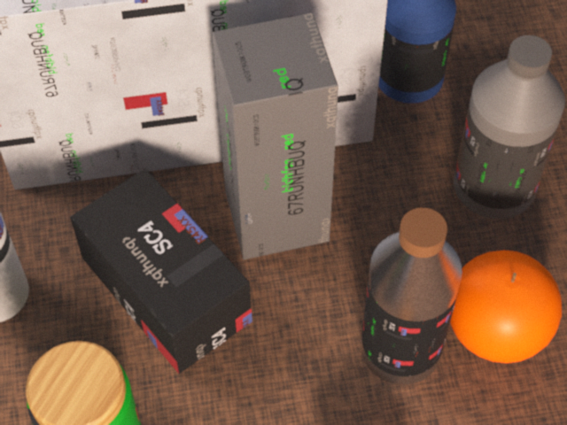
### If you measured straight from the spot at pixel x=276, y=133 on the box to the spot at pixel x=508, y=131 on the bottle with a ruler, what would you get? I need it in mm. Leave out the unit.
180

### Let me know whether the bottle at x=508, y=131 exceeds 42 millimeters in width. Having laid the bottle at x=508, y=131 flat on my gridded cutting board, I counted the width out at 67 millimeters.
Yes.

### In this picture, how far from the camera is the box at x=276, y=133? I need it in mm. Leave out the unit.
802

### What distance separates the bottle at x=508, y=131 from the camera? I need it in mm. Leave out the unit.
857

